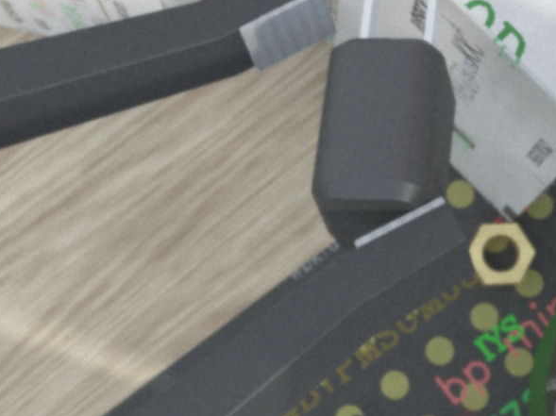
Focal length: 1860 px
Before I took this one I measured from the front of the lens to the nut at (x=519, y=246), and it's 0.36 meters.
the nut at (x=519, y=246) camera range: 0.36 meters
